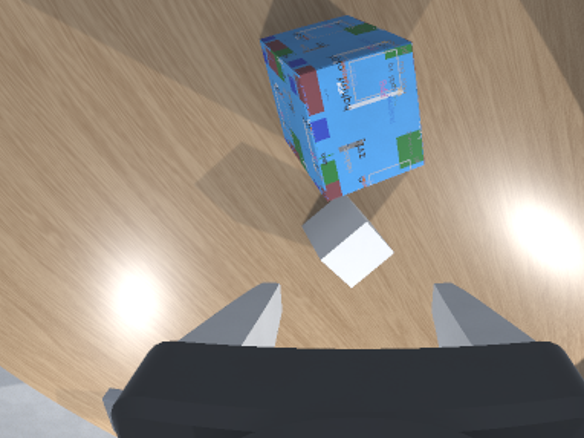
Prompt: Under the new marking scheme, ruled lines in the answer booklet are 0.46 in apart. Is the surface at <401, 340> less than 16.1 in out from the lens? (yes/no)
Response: No.

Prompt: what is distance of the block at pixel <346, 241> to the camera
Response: Approximately 14.1 in.

